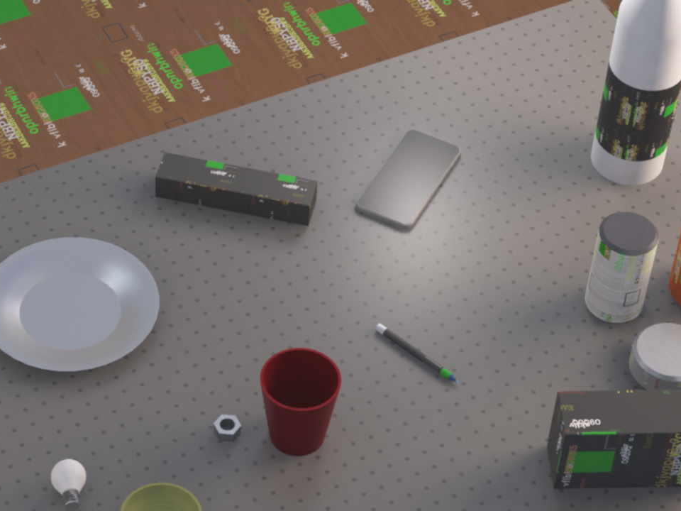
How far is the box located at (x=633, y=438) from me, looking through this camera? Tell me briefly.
The depth at the box located at (x=633, y=438) is 2.24m.
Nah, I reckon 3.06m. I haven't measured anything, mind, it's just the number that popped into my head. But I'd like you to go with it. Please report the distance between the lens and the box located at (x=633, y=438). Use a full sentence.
Along the camera's viewing axis, the box located at (x=633, y=438) is 2.24m out.
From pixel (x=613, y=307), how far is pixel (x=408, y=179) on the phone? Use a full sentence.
The distance from pixel (x=408, y=179) on the phone to pixel (x=613, y=307) is 0.31m.
